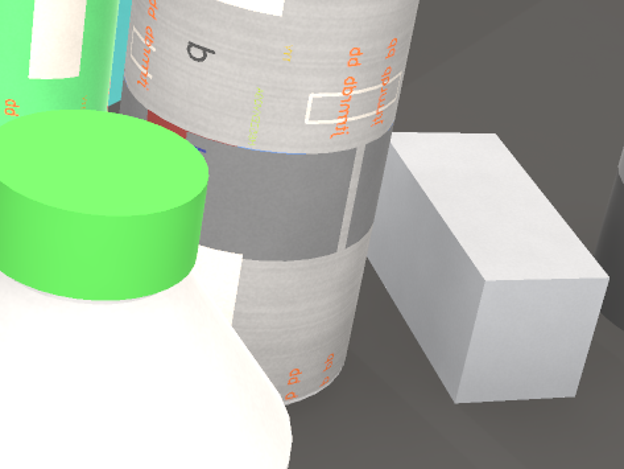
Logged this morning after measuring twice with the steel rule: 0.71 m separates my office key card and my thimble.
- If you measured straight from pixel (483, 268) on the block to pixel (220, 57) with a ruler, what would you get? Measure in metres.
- 0.097 m.
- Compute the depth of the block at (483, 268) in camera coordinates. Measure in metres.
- 0.43 m.
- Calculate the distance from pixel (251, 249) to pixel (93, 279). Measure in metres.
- 0.173 m.
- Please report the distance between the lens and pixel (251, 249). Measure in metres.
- 0.397 m.
